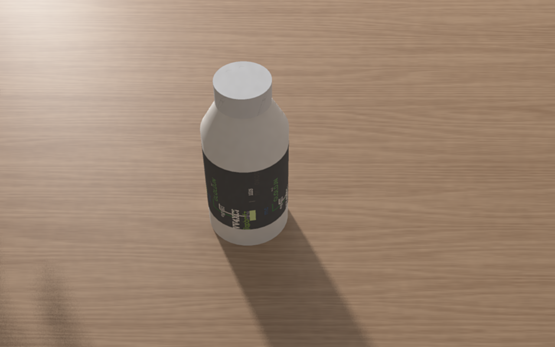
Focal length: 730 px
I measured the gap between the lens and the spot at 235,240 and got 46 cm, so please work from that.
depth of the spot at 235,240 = 46 cm
